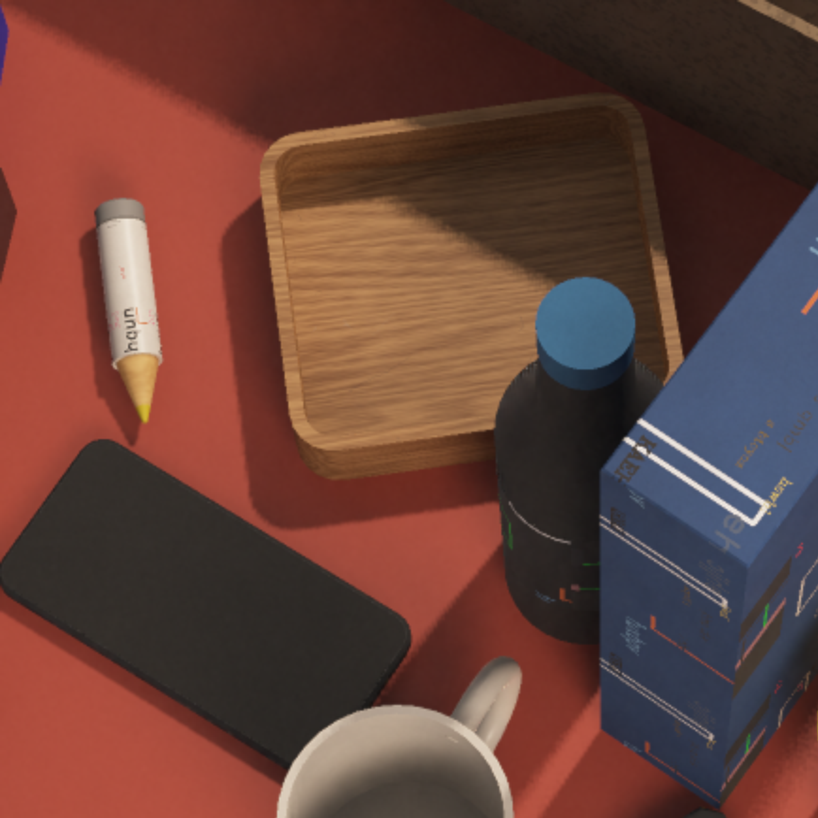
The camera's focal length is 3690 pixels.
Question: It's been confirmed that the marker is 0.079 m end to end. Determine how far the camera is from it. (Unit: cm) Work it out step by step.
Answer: Actual size = 7.9 cm (given)
Endpoints: (117, 198), (144, 423)
Apparent size = sqrt((144 - 117)**2 + (423 - 198)**2) = 227 px
Distance from the camera = focal length * actual size / apparent size = 3690 * 7.9 / 227 = 128.4 cm
